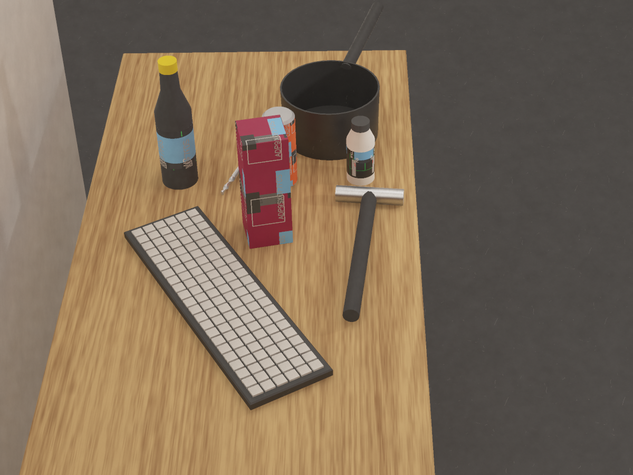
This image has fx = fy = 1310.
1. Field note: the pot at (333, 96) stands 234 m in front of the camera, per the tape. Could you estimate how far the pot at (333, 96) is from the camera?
It looks closer to 234 cm, so I'd double-check that 234 m.
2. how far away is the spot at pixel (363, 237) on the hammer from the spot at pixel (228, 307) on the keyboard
About 25 cm
